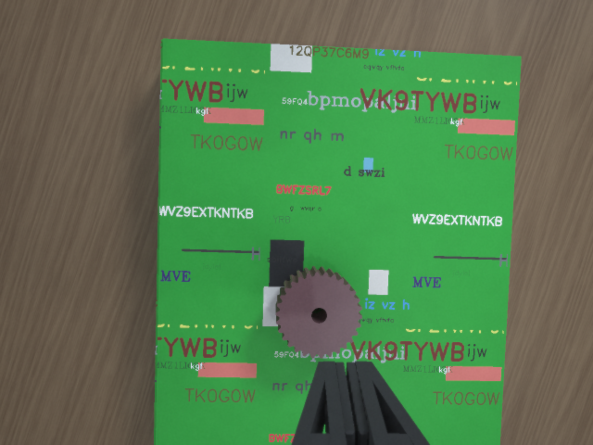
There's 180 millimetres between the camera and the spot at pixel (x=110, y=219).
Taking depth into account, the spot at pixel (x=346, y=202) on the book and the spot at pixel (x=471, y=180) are 51 millimetres apart.
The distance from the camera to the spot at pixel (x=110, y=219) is 180 millimetres.
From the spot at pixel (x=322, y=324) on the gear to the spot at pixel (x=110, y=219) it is 102 millimetres.
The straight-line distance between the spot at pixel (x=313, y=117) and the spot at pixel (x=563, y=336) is 152 millimetres.
